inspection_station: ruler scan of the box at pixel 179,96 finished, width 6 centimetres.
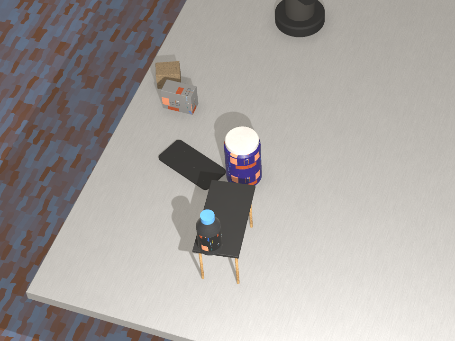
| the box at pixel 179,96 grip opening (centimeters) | 6 |
